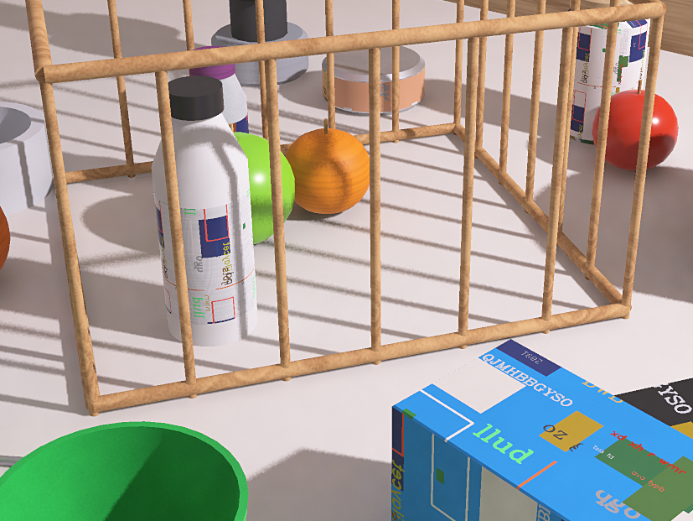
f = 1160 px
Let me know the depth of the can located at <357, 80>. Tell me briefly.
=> Somewhere near 0.912 metres.
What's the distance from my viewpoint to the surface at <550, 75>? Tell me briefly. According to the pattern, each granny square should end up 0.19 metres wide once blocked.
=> Around 1.003 metres.
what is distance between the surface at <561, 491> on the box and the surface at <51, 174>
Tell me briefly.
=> Roughly 0.515 metres in a straight line.
